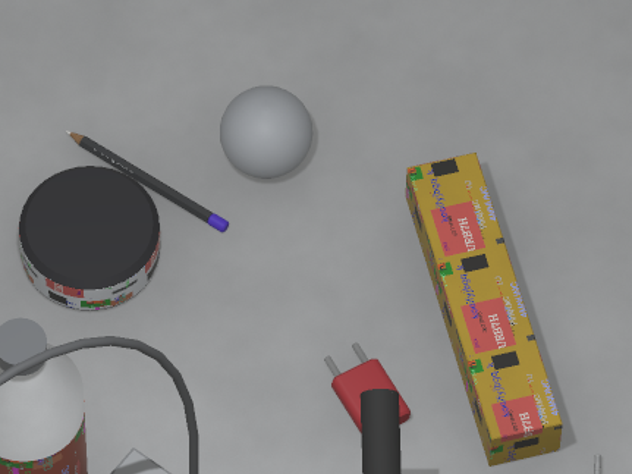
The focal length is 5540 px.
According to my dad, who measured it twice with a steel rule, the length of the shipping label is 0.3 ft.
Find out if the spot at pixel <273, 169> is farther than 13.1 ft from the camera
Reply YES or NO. NO
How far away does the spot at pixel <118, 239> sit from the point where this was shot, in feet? 10.9 ft
